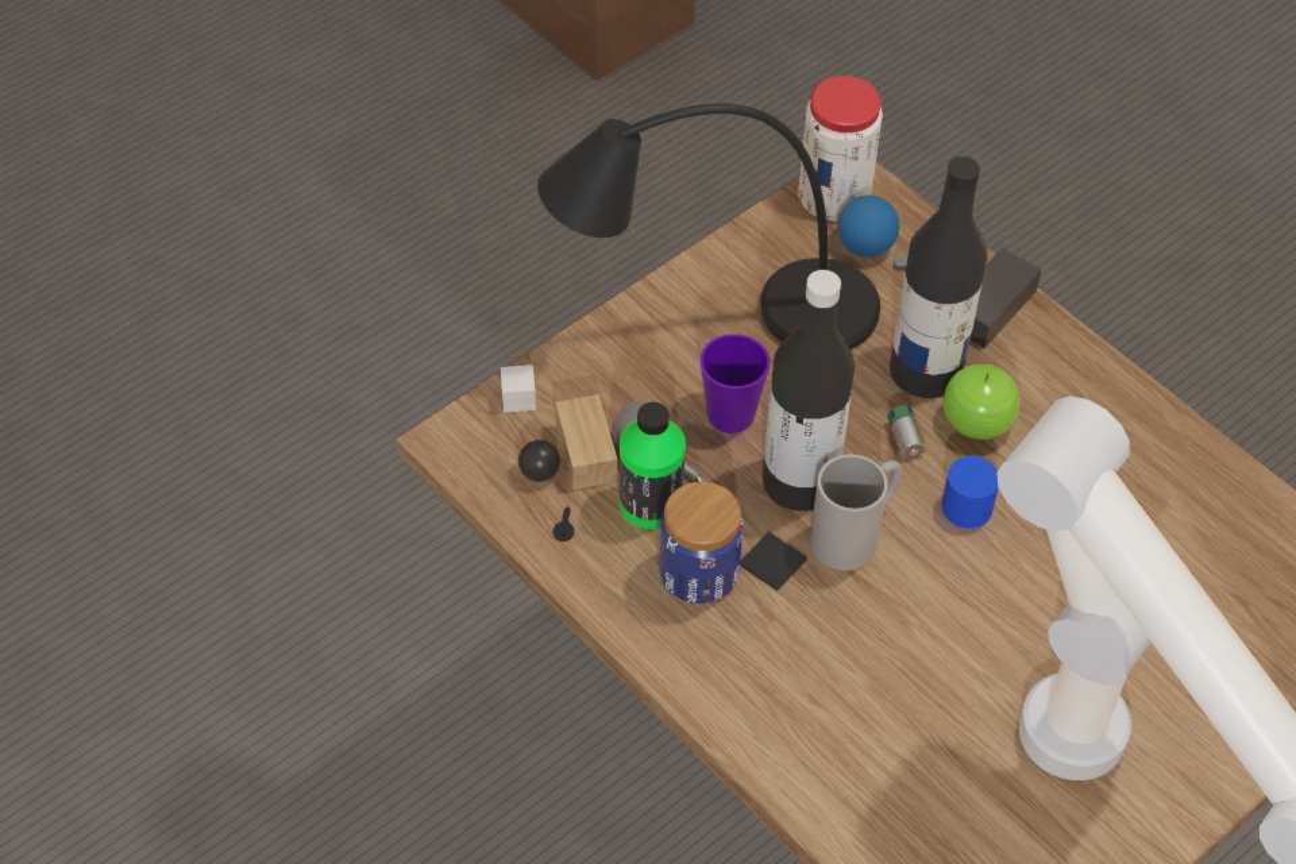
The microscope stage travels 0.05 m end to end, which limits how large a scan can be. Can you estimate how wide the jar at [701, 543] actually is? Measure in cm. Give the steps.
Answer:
Depth ≈ 205.0 cm
Edges: (660, 541), (741, 544)
Size in pixels = √((741 − 660)² + (544 − 541)²) = 81 px
Focal length ≈ 2200 px
Physical size = depth × size in pixels / focal length = 205.0 × 81 / 2200 = 7.5 cm
